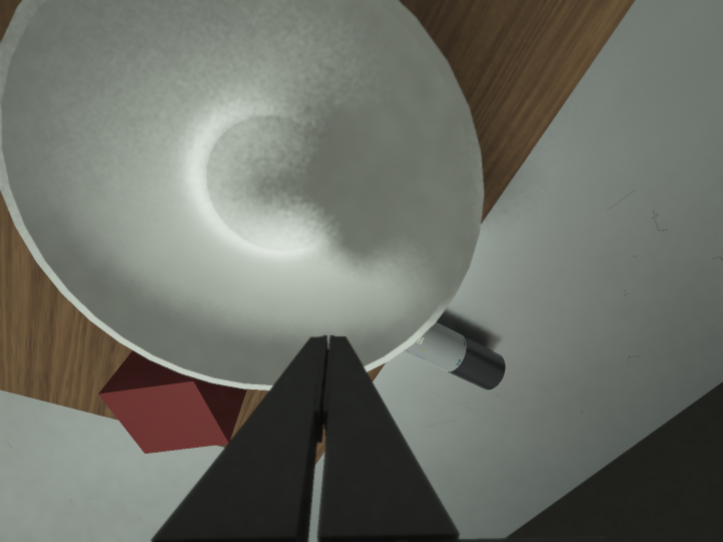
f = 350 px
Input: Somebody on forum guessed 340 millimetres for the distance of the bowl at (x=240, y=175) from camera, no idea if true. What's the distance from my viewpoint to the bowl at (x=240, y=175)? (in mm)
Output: Estimated at 145 millimetres.
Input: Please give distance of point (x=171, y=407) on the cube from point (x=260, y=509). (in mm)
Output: Around 108 millimetres, point to point.
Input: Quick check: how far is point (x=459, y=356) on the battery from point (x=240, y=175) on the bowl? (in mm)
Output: I'd say 132 millimetres.
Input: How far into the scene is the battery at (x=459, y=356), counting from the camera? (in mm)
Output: 176 millimetres from the camera.
